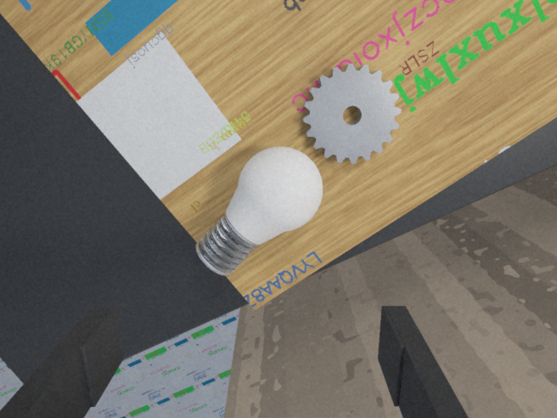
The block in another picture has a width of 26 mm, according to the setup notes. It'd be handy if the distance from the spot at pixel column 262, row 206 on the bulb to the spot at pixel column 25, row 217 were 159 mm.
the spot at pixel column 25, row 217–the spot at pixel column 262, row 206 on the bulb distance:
148 mm
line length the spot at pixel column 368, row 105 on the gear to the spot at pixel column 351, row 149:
24 mm
